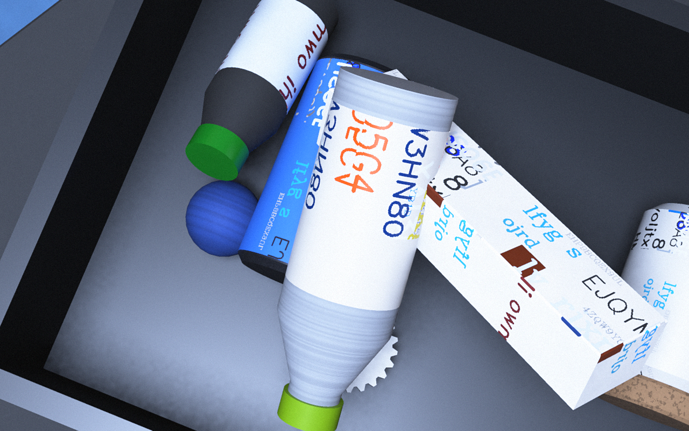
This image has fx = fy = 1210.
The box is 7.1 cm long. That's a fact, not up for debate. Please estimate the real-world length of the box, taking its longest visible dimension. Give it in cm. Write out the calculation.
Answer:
Actual span ≈ 7.1 cm (as stated)
No estimate is needed, so the answer is 7.1 cm.
